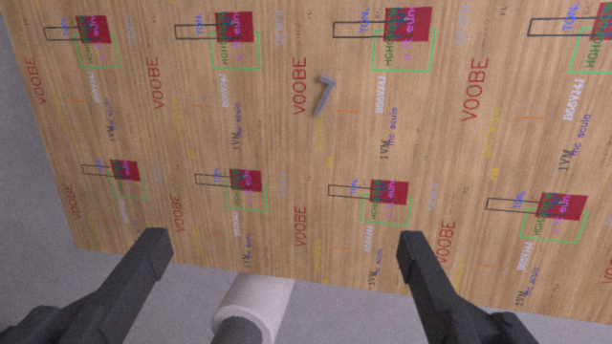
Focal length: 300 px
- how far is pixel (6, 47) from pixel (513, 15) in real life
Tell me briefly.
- Measured in 3D, the distance from pixel (513, 15) to pixel (6, 47) is 155 centimeters.
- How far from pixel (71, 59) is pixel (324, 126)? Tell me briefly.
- Straight-line distance, pixel (324, 126) to pixel (71, 59): 29 centimeters.
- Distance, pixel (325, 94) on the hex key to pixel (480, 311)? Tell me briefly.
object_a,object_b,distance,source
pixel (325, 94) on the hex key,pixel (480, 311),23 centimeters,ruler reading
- Taking depth into account, pixel (325, 94) on the hex key and pixel (480, 311) are 23 centimeters apart.
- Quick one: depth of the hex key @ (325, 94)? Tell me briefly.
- The depth of the hex key @ (325, 94) is 29 centimeters.
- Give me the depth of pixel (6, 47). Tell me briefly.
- Measured from the camera, pixel (6, 47) is 112 centimeters away.
